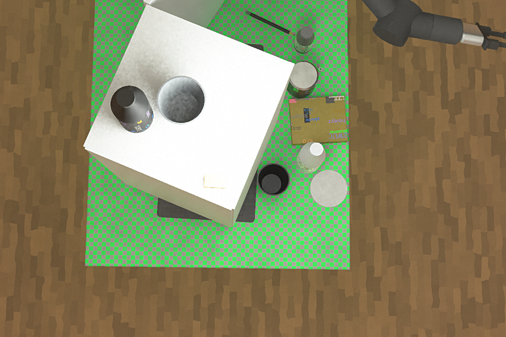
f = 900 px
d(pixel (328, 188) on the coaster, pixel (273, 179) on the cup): 14 cm.
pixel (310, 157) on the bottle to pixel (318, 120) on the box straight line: 19 cm.
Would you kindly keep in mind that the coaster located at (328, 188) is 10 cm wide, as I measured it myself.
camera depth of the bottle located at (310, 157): 228 cm.
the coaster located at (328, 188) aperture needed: 10 cm.
